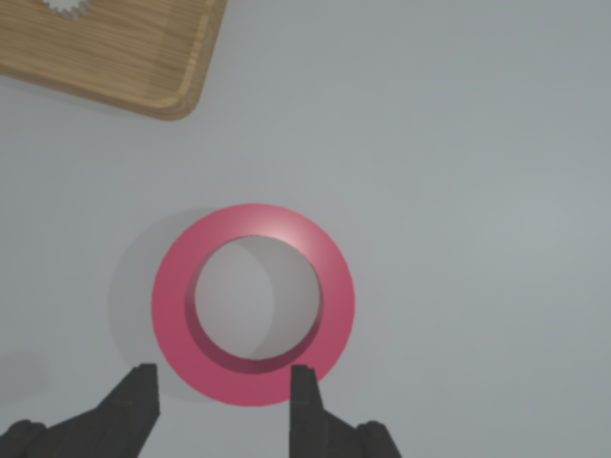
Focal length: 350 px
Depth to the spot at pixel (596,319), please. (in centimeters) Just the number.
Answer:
23.2
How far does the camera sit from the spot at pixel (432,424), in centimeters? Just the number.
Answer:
22.2
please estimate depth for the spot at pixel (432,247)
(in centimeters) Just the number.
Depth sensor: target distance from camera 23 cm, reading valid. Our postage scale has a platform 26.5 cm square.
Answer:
23
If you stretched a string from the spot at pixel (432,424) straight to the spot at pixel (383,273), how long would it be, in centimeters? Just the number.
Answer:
10.1
